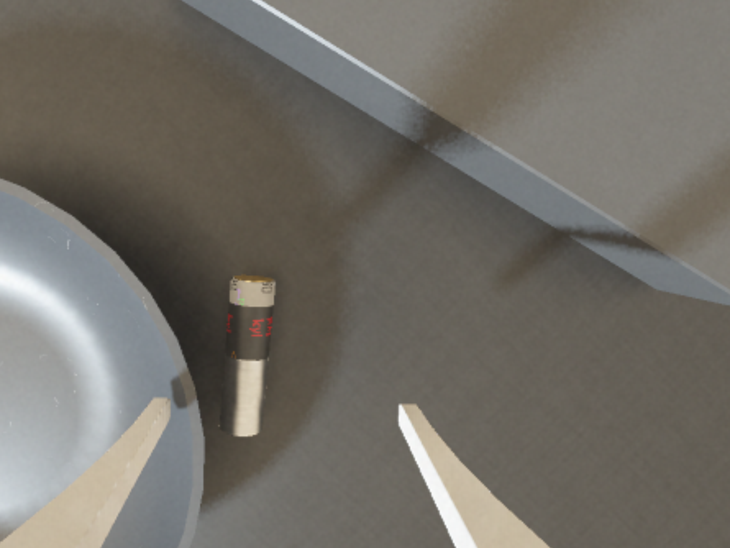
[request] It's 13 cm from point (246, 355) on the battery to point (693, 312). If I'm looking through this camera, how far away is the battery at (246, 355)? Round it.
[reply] Depth: 13 cm.
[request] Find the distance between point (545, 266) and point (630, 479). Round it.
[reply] It comes to 7 cm.
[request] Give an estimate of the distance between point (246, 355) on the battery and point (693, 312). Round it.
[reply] It's 13 cm, as stated.
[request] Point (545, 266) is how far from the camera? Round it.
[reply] 16 cm from the camera.
